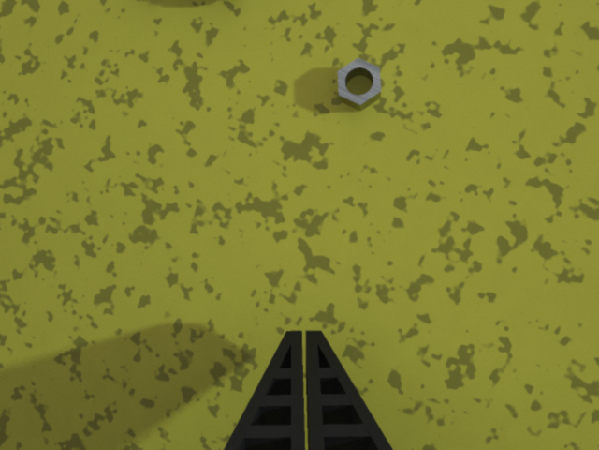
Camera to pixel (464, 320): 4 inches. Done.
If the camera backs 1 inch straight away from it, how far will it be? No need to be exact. 5 inches.
